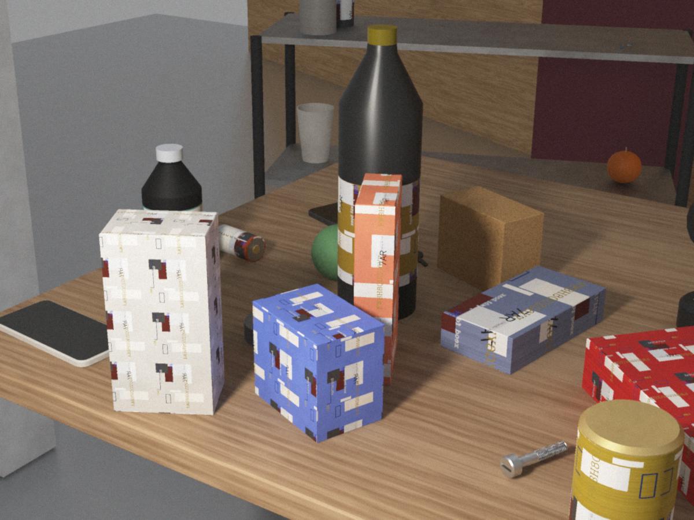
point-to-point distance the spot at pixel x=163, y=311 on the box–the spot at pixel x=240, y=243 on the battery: 36.9 cm.
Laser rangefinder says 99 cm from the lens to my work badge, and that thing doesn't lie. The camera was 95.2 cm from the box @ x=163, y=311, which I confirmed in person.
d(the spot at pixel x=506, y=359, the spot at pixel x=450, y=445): 14.7 cm.
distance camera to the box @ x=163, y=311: 95.2 cm.
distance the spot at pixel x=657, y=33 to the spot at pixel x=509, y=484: 142.4 cm.
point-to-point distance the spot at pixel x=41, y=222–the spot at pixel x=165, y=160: 244.9 cm.
